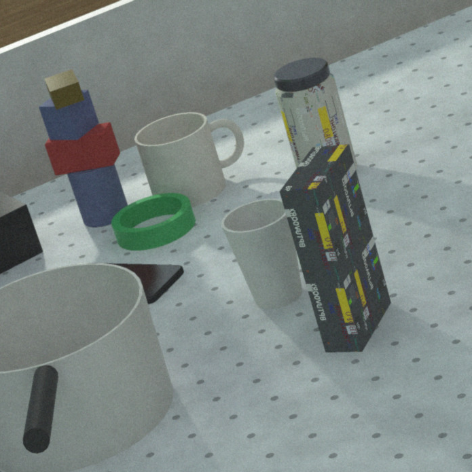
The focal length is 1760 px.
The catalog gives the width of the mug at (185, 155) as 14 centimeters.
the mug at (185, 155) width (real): 14 centimeters
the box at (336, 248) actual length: 22 centimeters
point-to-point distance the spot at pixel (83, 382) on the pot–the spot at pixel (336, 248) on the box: 29 centimeters
